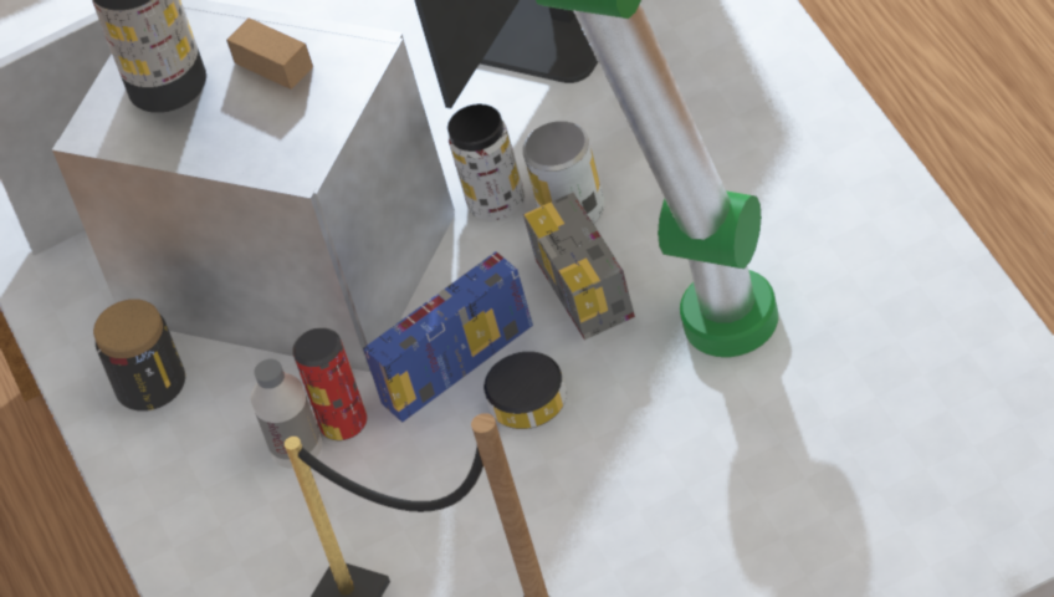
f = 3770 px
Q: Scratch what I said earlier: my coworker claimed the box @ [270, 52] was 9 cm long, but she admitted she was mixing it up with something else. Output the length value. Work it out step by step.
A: Distance ≈ 400.6 cm
Edge pixels: (230, 35), (309, 71)
Size in pixels = √((309 - 230)² + (71 - 35)²) = 87 px
Real size = distance · size in pixels / focal length = 400.6 · 87 / 3770 = 9.2 cm
